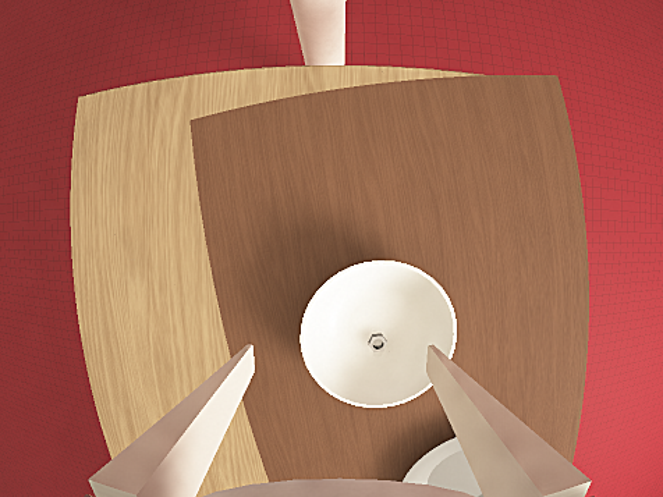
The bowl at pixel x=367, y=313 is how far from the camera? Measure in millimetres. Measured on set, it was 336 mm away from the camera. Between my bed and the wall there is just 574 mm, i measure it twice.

336

